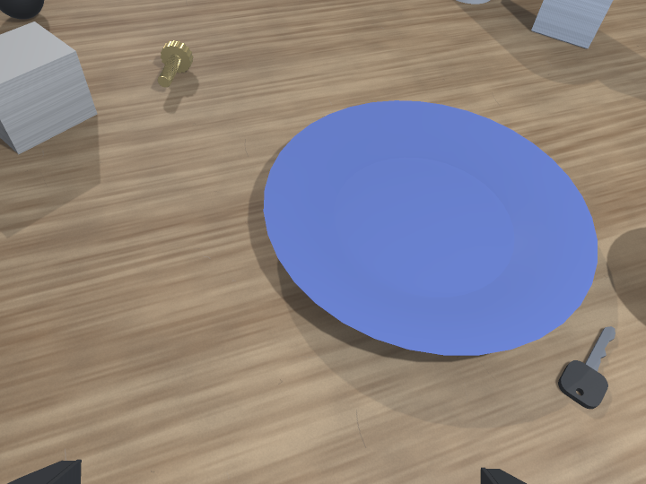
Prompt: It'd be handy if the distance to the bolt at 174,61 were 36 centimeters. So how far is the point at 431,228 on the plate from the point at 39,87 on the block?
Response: Roughly 26.6 centimeters.

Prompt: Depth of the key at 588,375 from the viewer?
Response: Looks like 27.4 centimeters.

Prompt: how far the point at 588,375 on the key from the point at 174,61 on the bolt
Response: approx 35 centimeters

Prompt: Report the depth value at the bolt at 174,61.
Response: Close to 39.9 centimeters.

